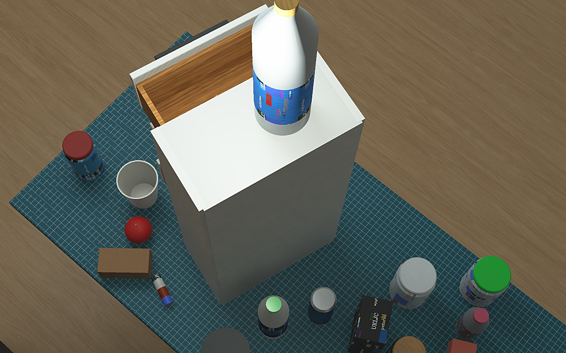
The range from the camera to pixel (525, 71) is 2.829 metres.
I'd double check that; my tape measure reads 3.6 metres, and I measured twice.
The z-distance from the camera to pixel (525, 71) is 3.6 metres.
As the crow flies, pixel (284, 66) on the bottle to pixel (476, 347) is 1.181 metres.
